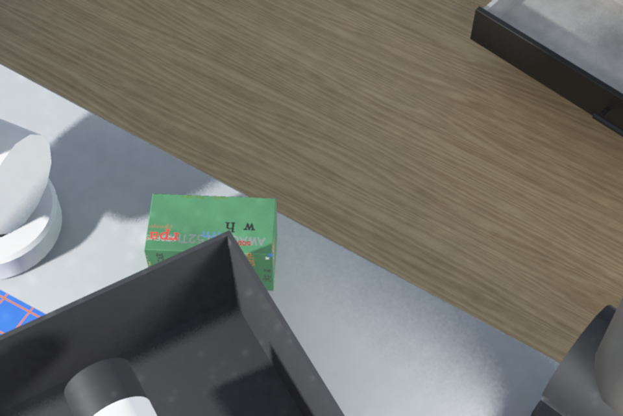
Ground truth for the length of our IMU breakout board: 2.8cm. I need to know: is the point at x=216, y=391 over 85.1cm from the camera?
Yes.
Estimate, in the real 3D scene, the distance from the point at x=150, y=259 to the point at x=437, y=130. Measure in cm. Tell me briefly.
About 108.6cm.
